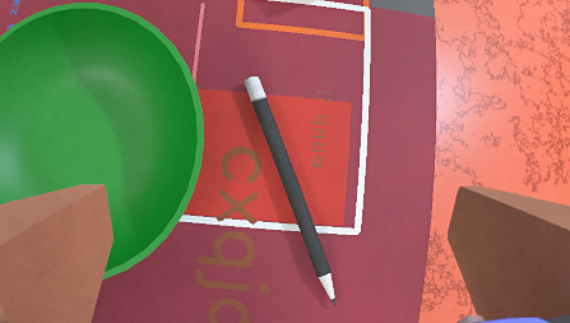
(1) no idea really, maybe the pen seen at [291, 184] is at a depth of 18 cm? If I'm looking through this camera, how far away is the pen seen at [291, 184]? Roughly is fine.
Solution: 21 cm
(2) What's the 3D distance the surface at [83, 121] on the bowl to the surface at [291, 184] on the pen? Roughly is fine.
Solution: 11 cm
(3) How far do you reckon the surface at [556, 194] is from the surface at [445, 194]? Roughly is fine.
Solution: 43 cm
